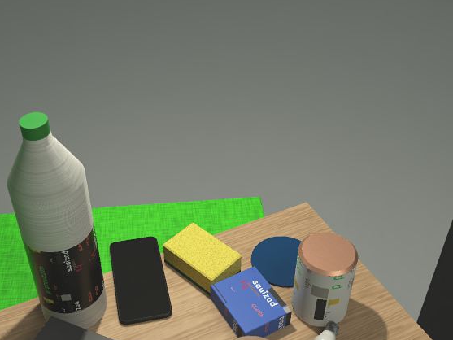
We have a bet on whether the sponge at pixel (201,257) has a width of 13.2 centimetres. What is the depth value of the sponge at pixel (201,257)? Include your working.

Actual size ≈ 9.9 cm
Opposite edges: (174, 237), (227, 277)
Size in the image = sqrt((227 - 174)^2 + (277 - 237)^2) = 66 px
Focal length ≈ 600 px
Distance = focal length * actual size / size in the image = 600 * 9.9 / 66 = 90.0 cm
